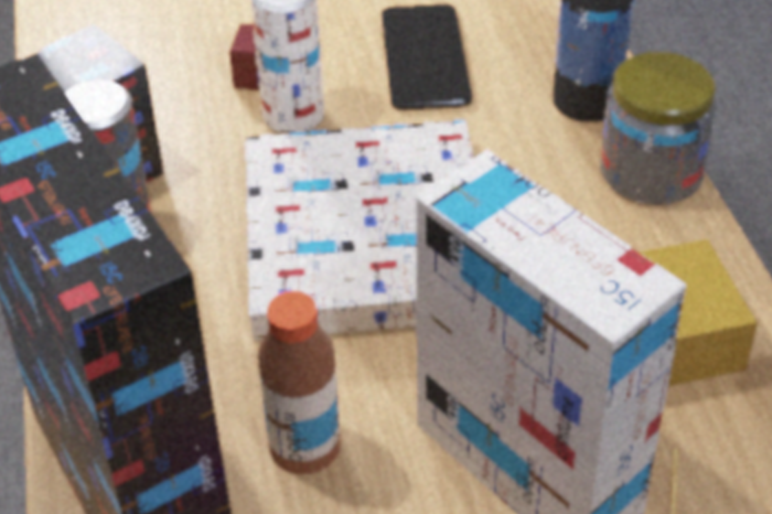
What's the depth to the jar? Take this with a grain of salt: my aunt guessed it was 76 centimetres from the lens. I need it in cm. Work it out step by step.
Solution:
Physical size ≈ 11.7 cm
Endpoints: (645, 201), (670, 53)
Size in pixels = √((670 − 645)² + (201 − 53)²) = 150 px
Focal length ≈ 1310 px
Depth = focal length × physical size ÷ size in pixels = 1310 × 11.7 ÷ 150 = 102.2 cm
